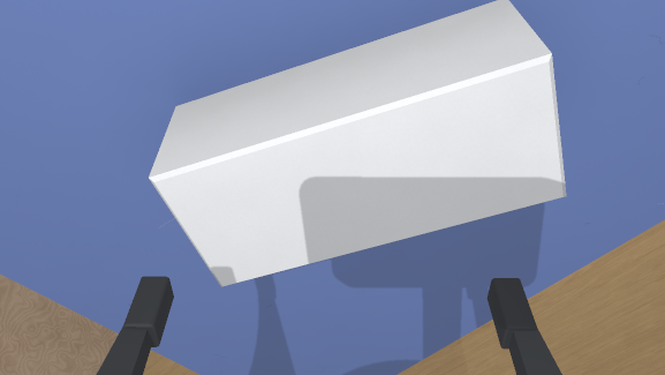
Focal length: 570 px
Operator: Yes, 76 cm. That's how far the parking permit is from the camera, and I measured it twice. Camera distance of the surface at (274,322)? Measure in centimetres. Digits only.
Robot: 31.1
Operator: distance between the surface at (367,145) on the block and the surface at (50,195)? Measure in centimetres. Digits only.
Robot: 15.7
